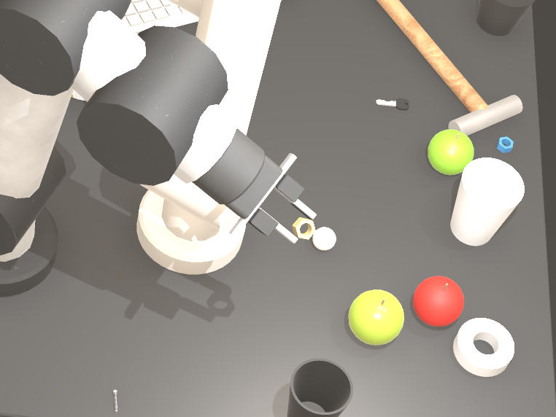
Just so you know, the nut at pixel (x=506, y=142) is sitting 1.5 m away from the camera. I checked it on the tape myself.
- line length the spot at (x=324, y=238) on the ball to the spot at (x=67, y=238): 0.24 m
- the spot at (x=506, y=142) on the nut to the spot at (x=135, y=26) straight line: 0.41 m
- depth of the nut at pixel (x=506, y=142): 1.5 m
